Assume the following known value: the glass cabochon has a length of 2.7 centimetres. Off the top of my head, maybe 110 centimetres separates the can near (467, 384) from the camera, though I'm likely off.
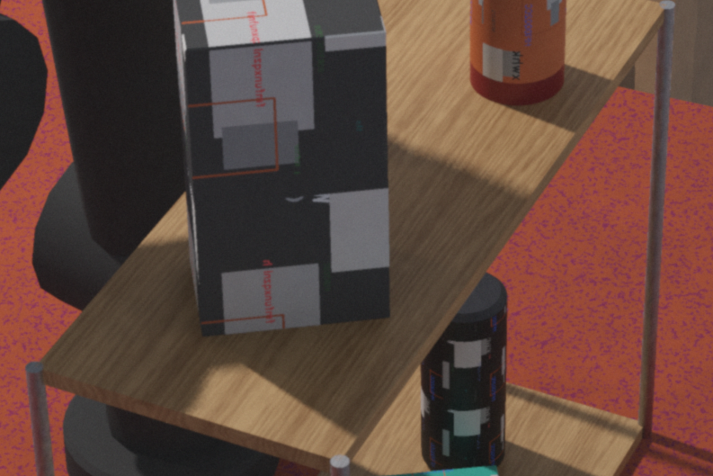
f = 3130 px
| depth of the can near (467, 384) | 191 centimetres |
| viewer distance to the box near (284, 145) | 151 centimetres |
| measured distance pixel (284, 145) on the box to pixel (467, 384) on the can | 43 centimetres |
